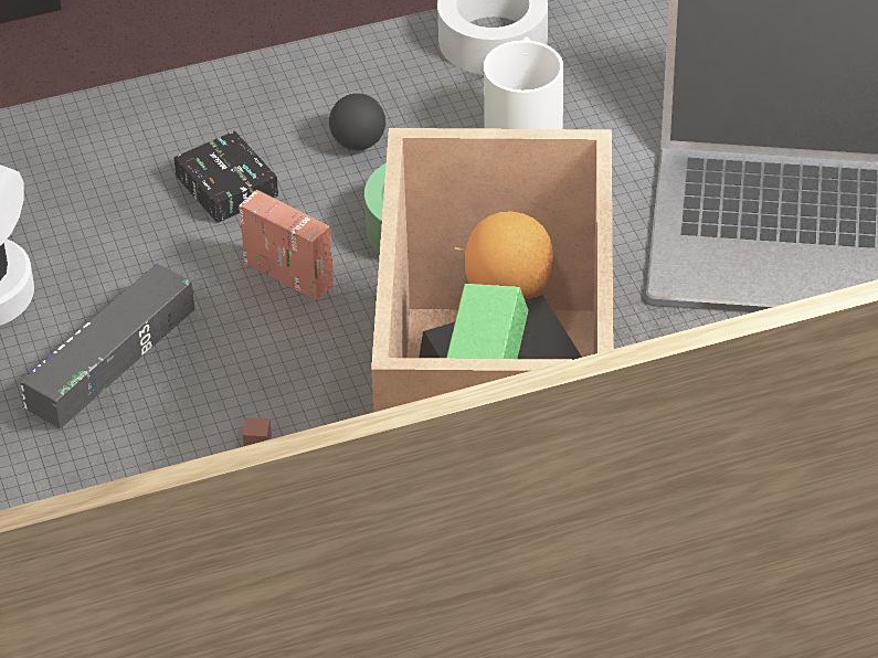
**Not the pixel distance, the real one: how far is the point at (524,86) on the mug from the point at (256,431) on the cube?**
I'd say 0.51 meters.

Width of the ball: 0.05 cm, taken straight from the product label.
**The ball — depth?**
Roughly 2.93 meters from the viewpoint.

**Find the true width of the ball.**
0.05 cm can't be right. It looks like about 0.05 meters.

